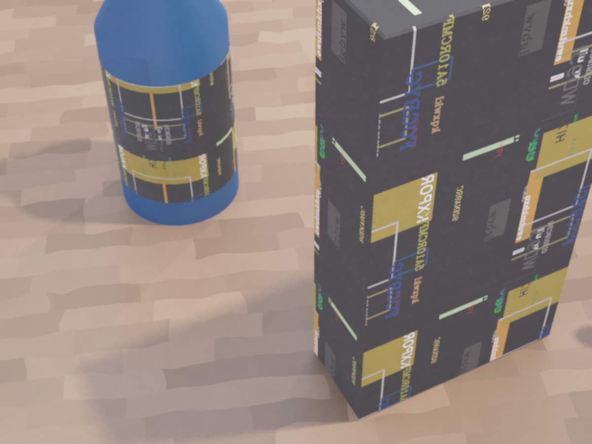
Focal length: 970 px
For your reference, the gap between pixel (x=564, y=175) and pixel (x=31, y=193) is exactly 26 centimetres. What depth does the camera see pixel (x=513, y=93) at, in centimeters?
29.1 centimetres
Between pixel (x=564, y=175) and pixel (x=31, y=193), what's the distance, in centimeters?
26 centimetres
